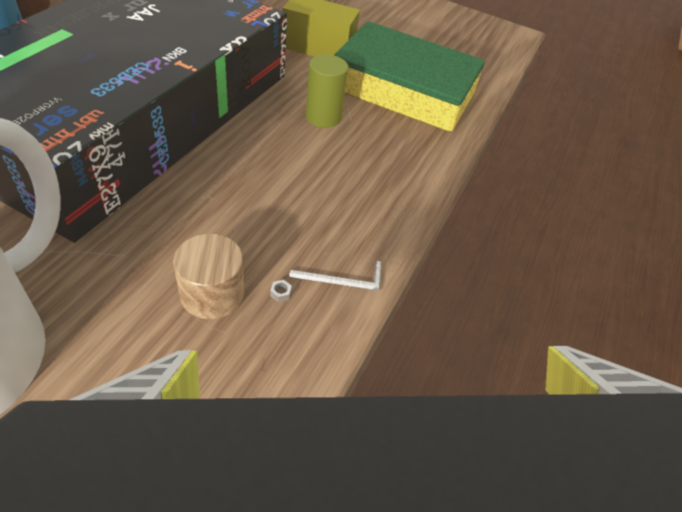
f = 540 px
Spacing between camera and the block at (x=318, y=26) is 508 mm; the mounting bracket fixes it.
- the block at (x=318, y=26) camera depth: 508 mm
